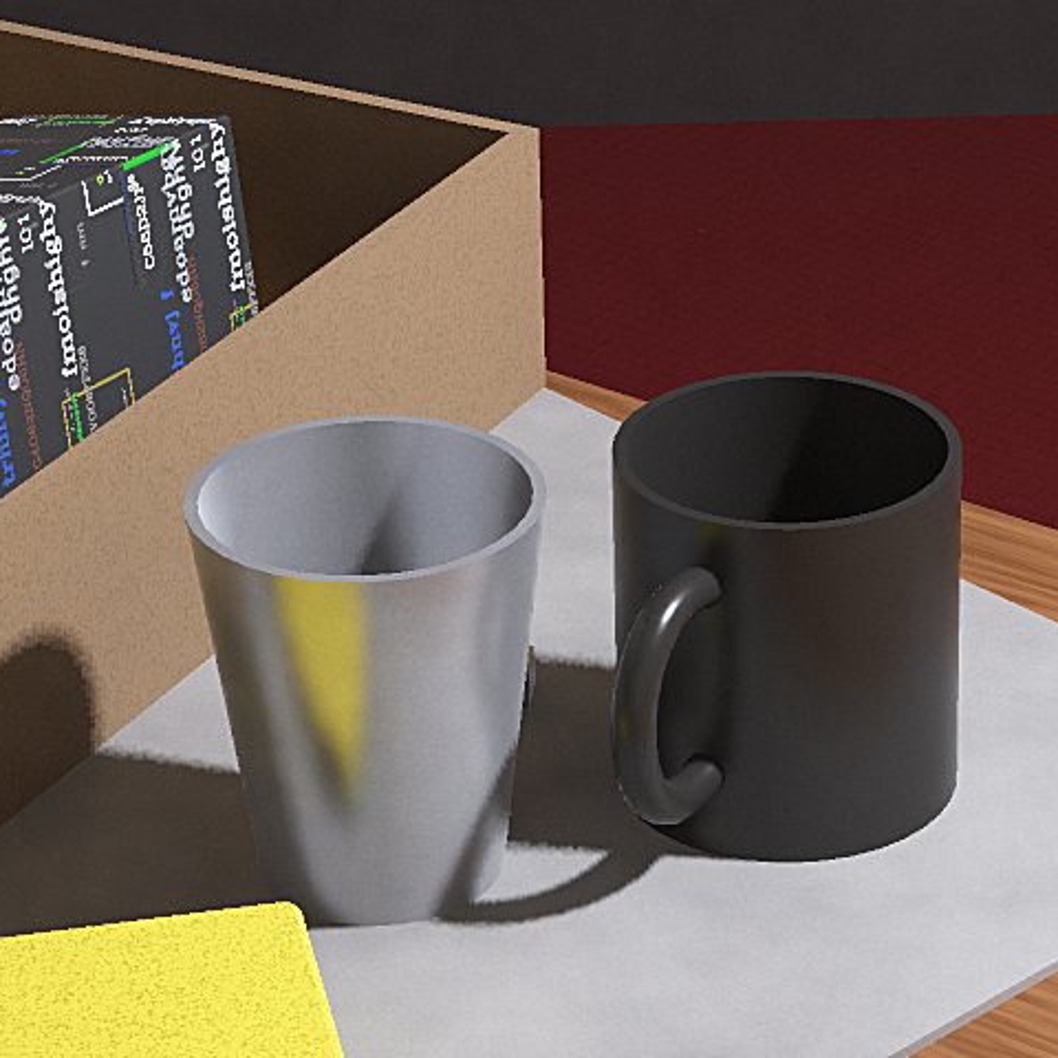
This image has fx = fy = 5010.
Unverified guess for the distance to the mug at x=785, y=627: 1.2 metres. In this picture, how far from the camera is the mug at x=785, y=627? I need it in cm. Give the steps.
Actual size ~ 11.5 cm
Edges: (786, 371), (786, 860)
Size in pixels = 860 - 371 = 489 px
Depth = focal length * actual size / size in pixels = 5010 * 11.5 / 489 = 117.8 cm
